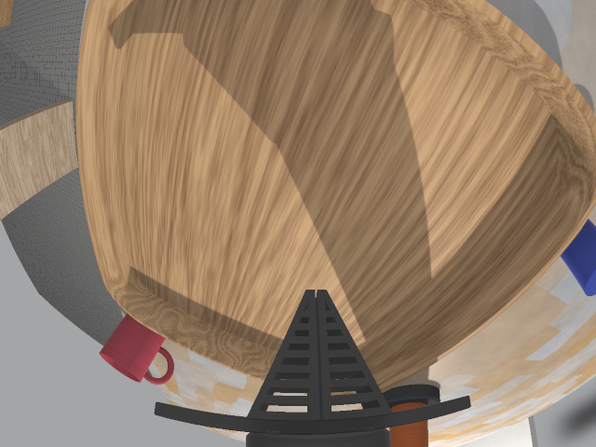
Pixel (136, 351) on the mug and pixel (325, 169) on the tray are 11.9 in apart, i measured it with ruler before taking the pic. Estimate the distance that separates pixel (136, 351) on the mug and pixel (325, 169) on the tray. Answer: 11.9 in
